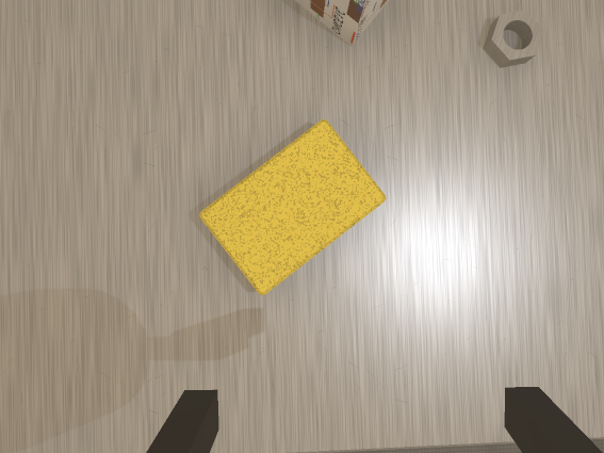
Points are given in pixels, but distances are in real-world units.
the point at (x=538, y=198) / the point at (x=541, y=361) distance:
4.5 in.
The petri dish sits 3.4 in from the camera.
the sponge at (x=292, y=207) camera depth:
13.6 in.
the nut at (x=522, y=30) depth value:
14.6 in.
